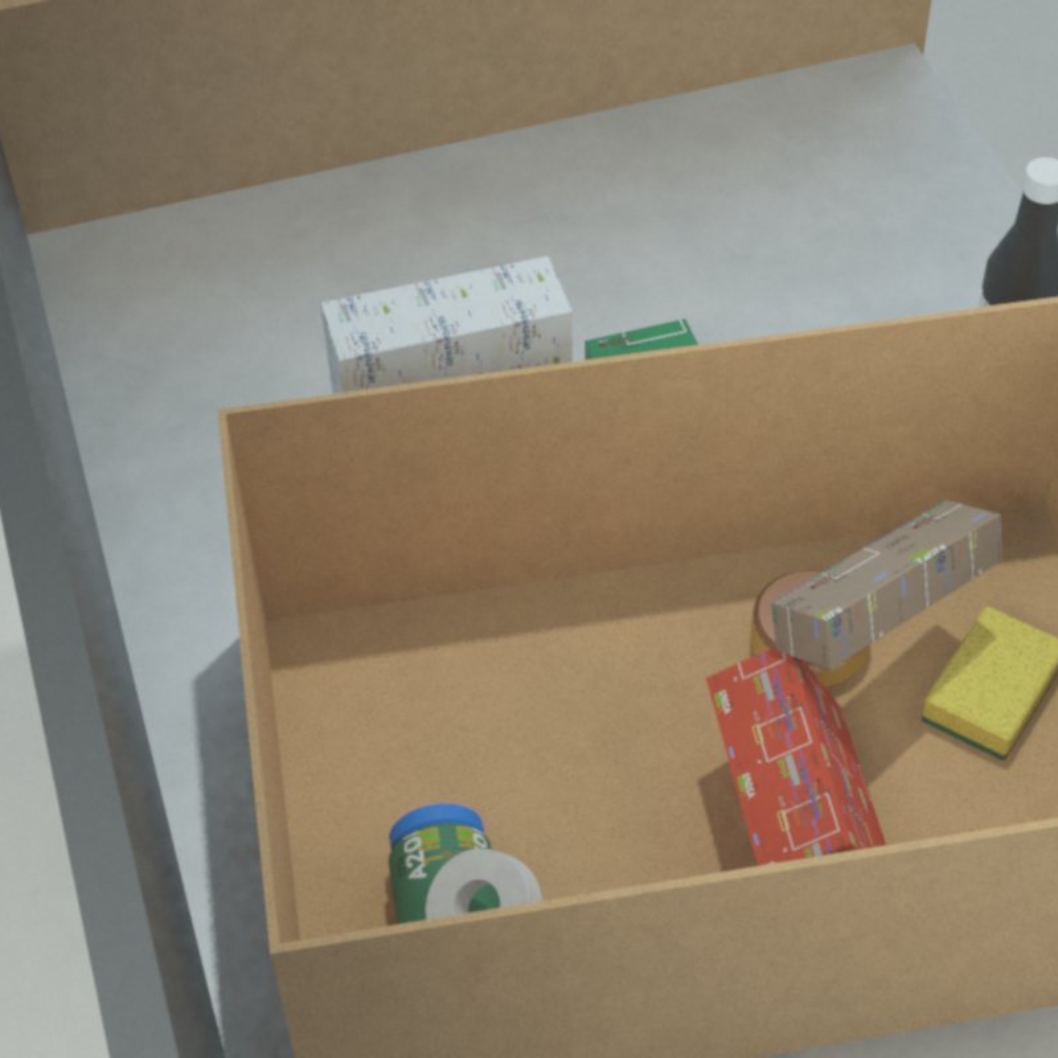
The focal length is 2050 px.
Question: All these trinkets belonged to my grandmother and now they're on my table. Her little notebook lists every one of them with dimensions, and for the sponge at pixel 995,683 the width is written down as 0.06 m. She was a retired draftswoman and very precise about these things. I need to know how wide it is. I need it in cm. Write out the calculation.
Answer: Physical size = 6.0 cm (as stated)
Answer: 6.0 cm
